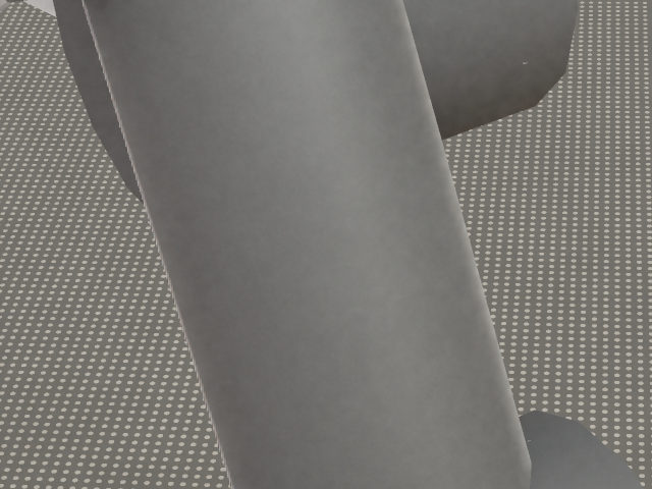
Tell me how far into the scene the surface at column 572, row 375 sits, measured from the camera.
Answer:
1987 millimetres
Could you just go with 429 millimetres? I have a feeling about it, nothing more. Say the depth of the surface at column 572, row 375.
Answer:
1987 millimetres
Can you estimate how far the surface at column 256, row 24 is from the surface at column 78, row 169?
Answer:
1865 millimetres
